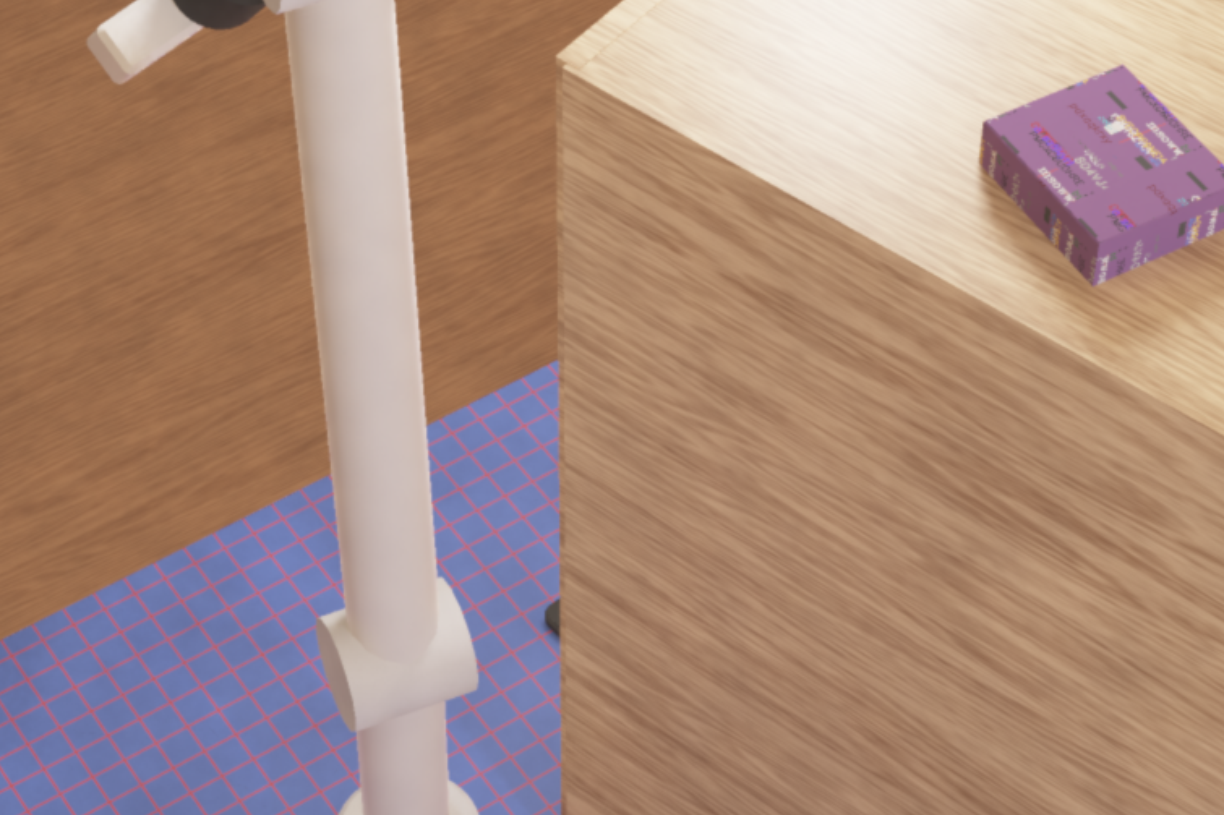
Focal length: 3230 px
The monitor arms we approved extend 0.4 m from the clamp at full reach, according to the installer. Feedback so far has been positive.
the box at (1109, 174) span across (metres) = 0.1
